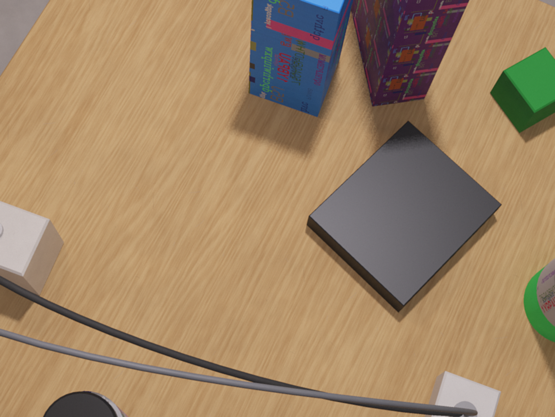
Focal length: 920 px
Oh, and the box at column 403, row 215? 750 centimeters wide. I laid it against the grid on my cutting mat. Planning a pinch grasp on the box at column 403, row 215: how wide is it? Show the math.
750 centimeters can't be right, so I'll go by the picture.
Distance ≈ 86.8 cm
Endpoints: (350, 267), (453, 161)
Apparent size = √((453 - 350)² + (267 - 161)²) = 148 px
Real size = distance · apparent size / focal length = 86.8 · 148 / 920 = 14.0 cm
